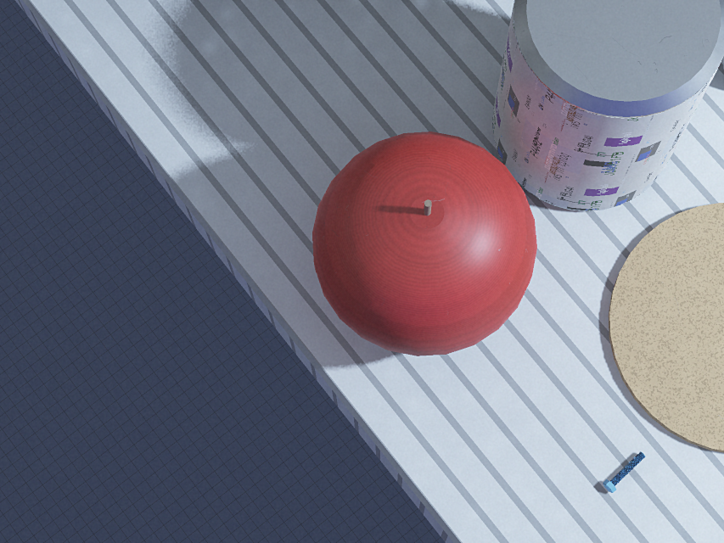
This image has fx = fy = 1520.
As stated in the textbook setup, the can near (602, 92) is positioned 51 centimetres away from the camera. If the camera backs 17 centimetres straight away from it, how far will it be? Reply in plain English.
That comes to 68 centimetres.
